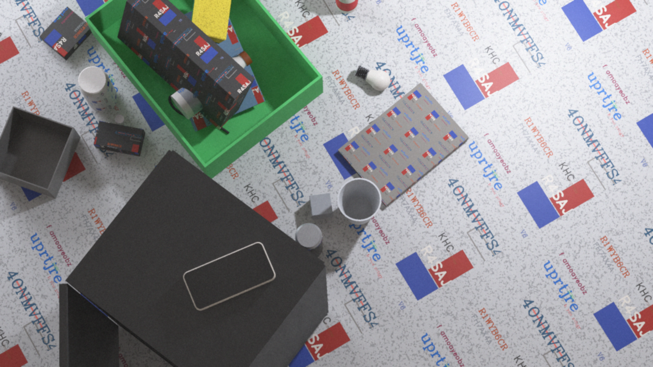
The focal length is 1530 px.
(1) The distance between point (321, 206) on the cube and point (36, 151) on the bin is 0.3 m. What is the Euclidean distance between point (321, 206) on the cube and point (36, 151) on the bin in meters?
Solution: 0.3 m
